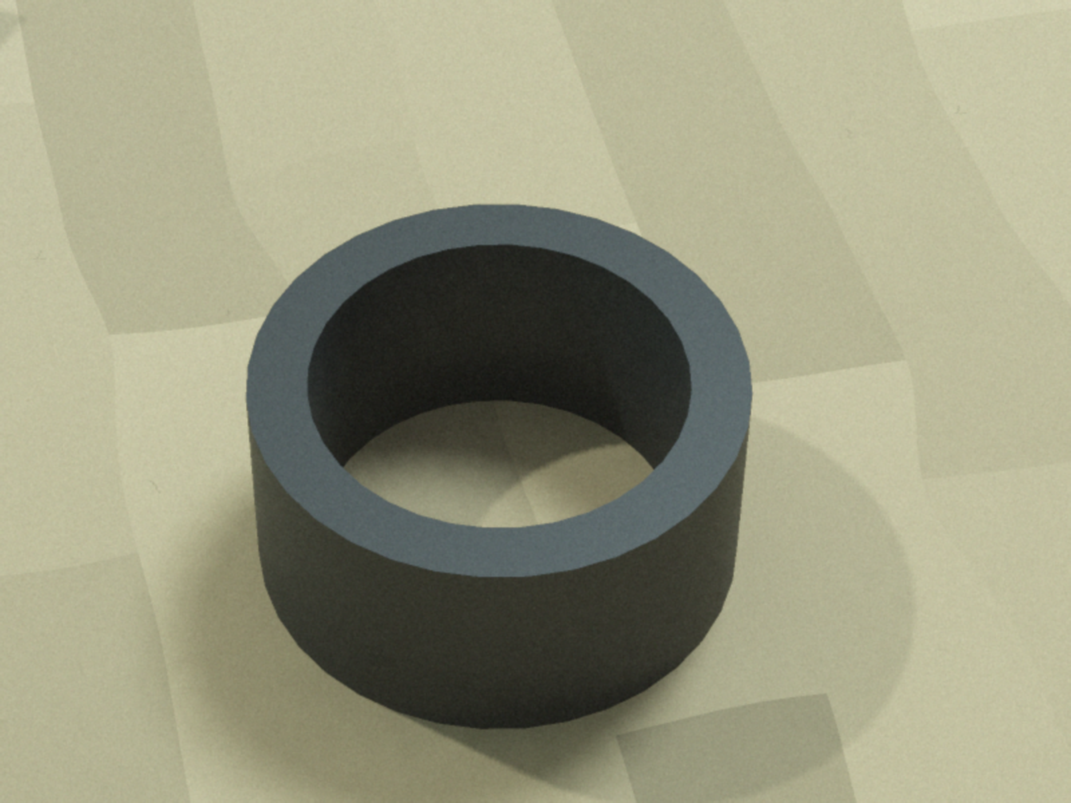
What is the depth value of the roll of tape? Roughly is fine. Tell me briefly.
Maybe 64 cm.

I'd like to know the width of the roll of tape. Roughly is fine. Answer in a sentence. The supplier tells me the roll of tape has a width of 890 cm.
About 10 cm, going by the photo. Is 890 cm a typo?

